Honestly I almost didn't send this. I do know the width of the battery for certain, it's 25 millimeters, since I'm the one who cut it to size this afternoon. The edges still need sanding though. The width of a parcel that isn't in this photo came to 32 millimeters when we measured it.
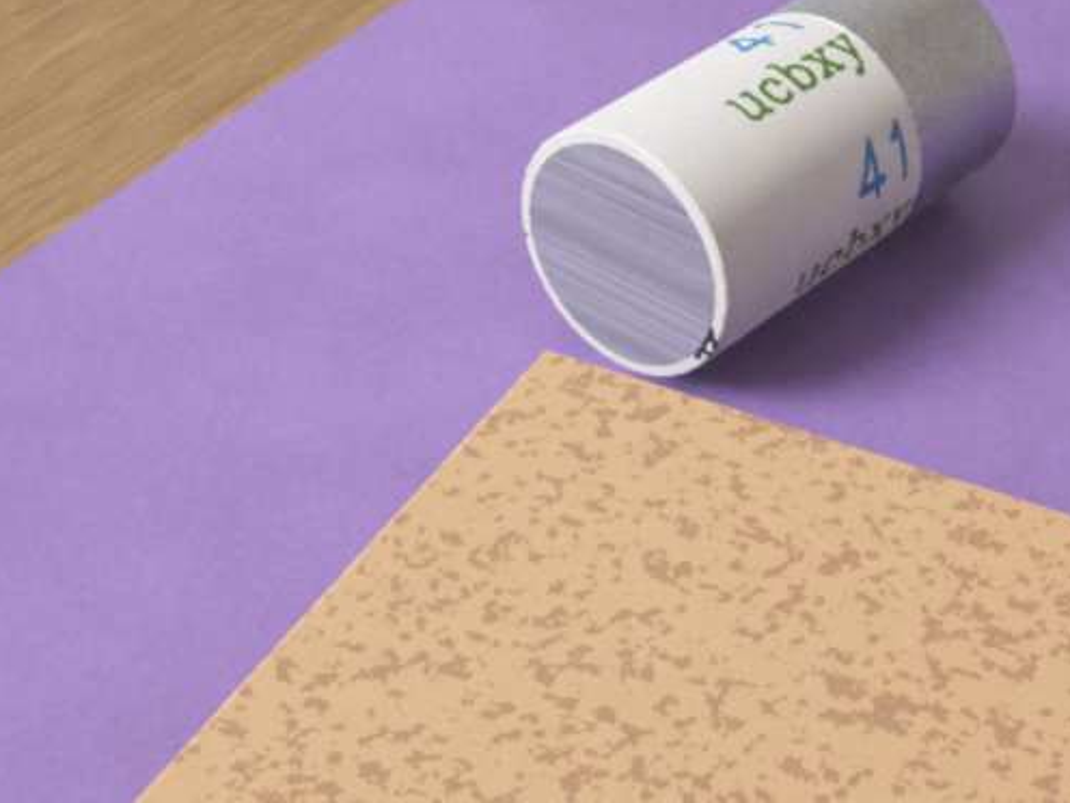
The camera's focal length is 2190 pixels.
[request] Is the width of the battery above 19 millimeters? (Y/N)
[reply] Y
